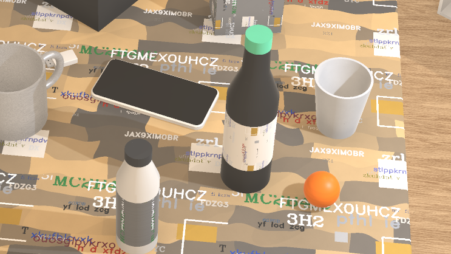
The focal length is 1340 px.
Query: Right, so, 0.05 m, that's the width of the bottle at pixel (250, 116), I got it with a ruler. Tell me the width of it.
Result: 0.05 m
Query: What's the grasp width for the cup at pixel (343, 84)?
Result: 0.05 m
